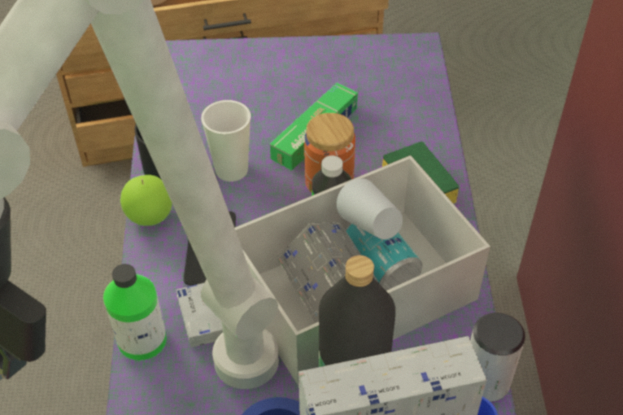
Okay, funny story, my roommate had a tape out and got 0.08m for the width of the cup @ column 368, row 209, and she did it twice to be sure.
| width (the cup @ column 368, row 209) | 0.08m. |
